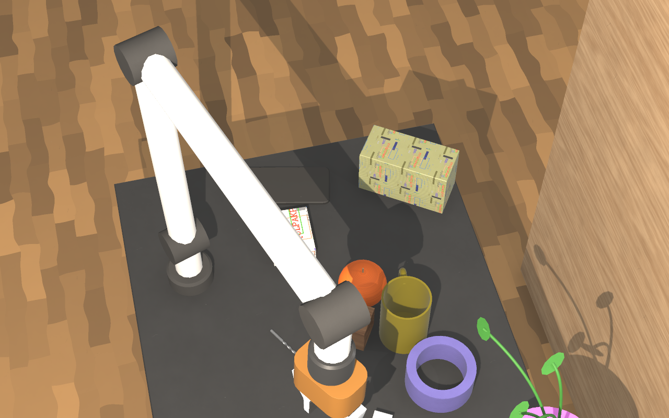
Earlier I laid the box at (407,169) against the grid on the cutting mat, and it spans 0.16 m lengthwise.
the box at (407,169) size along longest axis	0.16 m
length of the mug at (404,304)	0.12 m
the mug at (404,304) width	0.07 m
